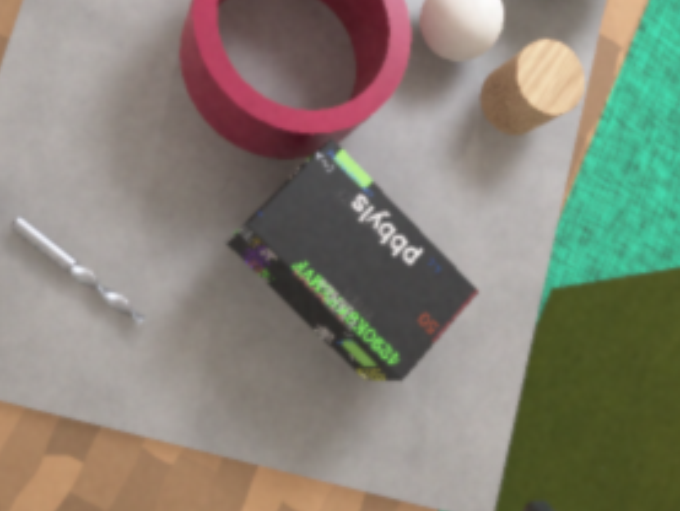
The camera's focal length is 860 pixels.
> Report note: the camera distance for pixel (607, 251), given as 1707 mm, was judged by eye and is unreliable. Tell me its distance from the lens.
about 1250 mm
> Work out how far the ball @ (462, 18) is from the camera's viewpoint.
about 404 mm
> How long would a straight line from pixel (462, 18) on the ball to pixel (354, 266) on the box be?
about 133 mm
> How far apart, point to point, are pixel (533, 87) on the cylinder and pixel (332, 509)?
about 218 mm
